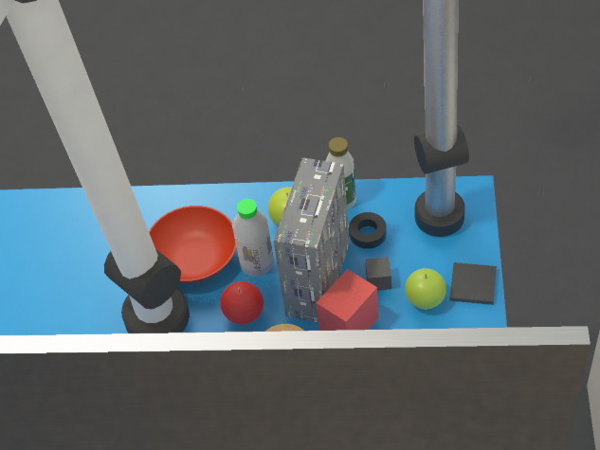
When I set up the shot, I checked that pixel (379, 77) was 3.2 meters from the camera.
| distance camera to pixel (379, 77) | 3.2 meters |
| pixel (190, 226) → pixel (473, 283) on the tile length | 0.5 meters |
